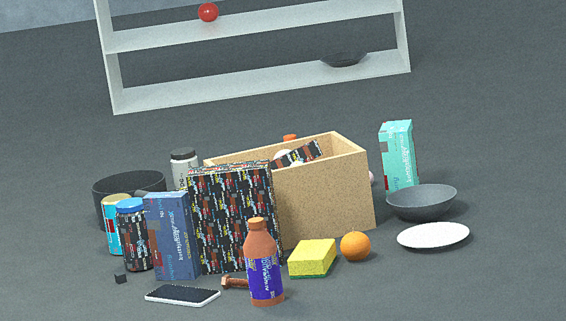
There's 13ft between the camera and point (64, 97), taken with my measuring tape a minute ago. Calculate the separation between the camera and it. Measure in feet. It's 13ft.
